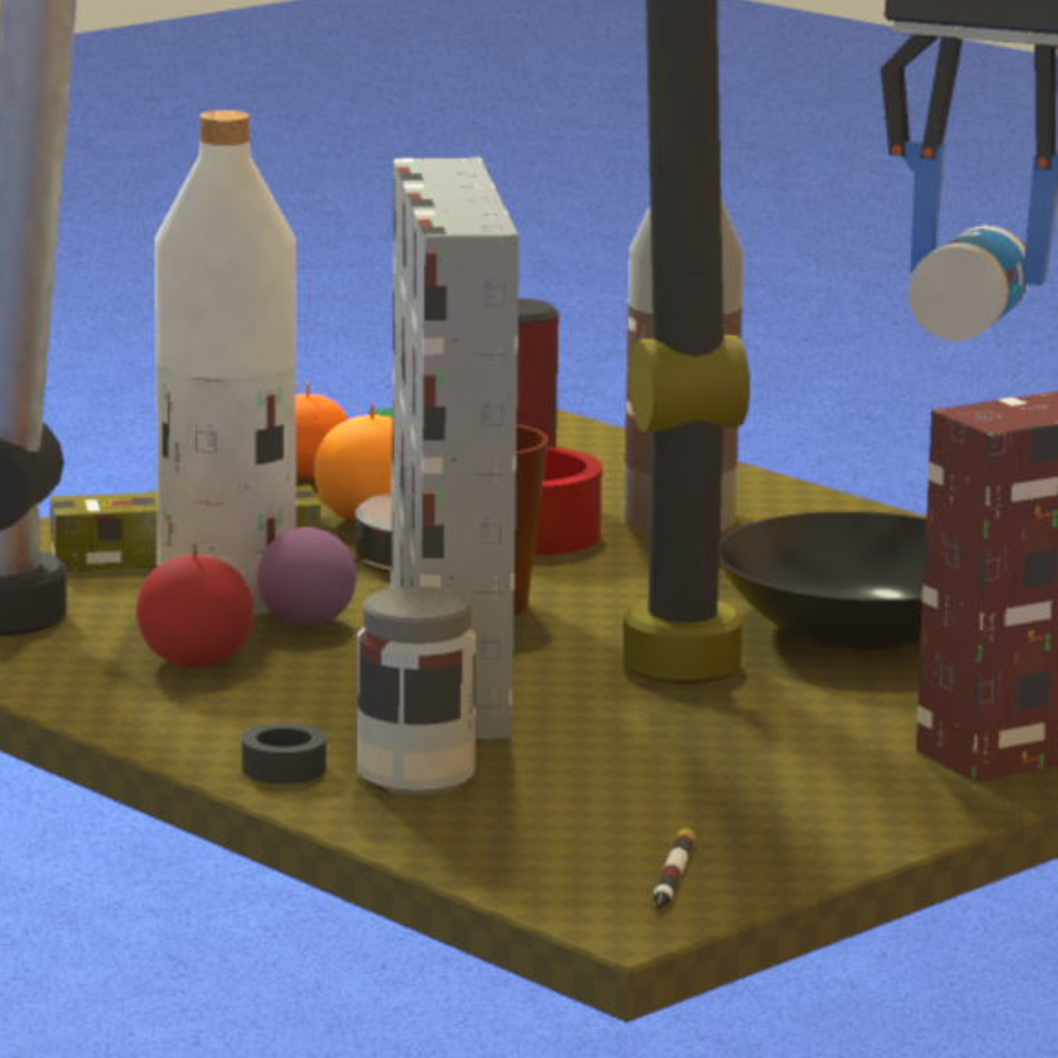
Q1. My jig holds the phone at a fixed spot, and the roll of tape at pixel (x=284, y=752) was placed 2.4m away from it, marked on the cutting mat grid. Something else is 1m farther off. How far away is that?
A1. 3.4m

